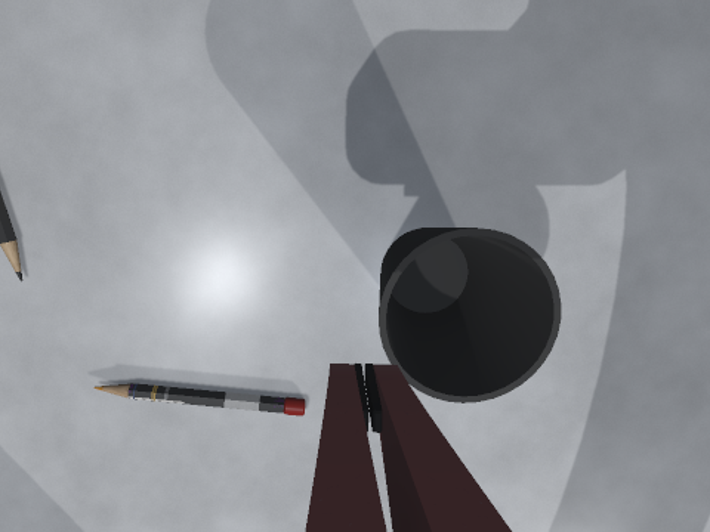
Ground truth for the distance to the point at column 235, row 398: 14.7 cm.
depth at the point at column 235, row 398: 14.7 cm
